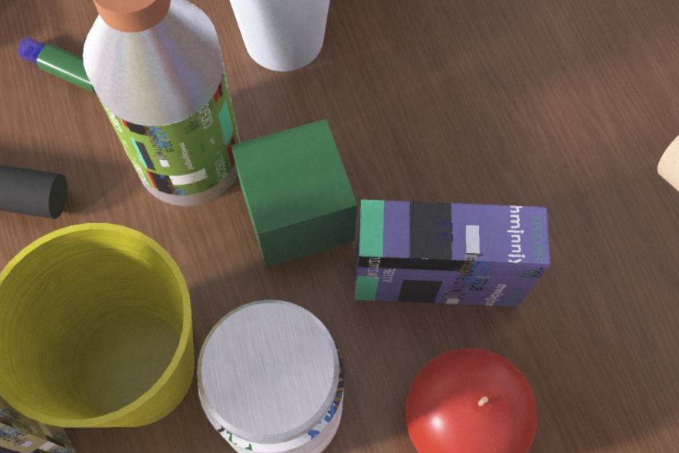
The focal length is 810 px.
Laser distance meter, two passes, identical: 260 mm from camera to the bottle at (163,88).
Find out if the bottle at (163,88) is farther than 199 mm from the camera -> yes
